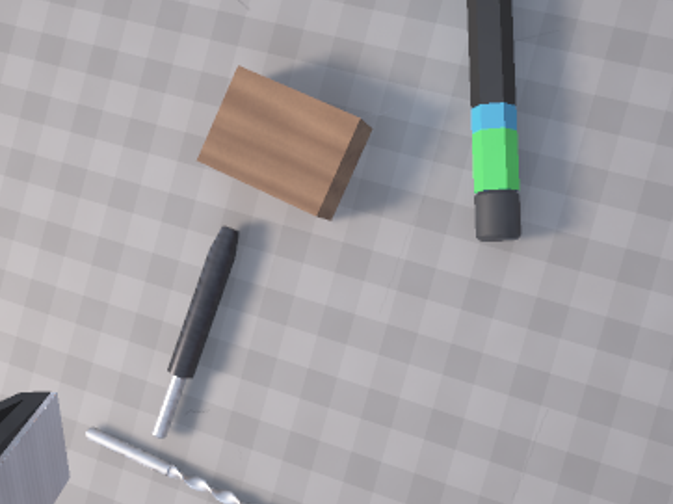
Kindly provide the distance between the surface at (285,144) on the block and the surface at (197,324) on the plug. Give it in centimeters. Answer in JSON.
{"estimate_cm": 5.2}
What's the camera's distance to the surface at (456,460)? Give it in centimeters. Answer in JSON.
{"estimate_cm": 20.2}
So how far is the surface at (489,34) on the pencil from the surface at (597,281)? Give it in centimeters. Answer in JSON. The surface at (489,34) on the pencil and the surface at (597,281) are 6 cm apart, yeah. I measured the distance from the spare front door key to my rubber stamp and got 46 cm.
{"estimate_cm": 6}
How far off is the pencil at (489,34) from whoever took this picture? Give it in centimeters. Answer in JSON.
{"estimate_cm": 18}
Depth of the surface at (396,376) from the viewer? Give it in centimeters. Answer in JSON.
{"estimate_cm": 19.2}
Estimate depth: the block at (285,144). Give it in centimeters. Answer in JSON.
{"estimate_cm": 18.8}
